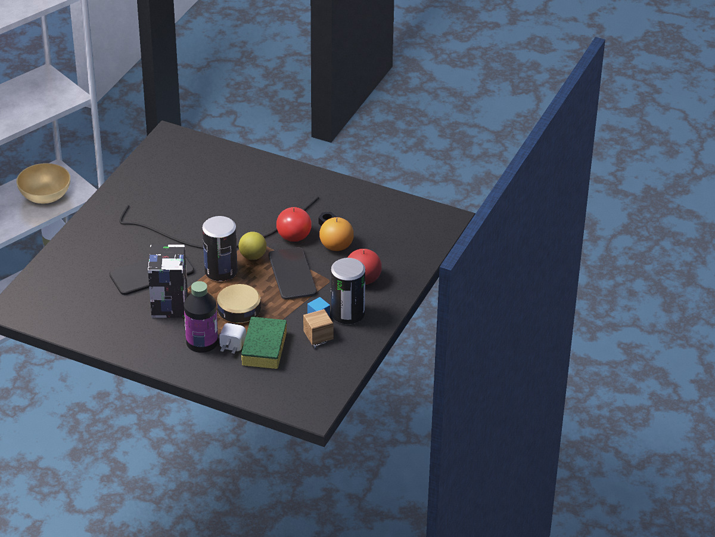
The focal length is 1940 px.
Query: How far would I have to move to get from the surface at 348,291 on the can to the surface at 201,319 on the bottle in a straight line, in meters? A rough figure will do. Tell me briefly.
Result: Estimated: 0.3 m.
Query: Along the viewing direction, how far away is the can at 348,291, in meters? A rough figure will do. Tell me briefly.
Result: Looks like 3.7 m.
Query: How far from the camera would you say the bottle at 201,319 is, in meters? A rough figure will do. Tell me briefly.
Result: The camera is 3.7 m from the bottle at 201,319.
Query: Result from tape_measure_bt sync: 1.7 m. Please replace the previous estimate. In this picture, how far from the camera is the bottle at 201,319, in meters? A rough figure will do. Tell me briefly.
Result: I'll go with the given 1.7 m.
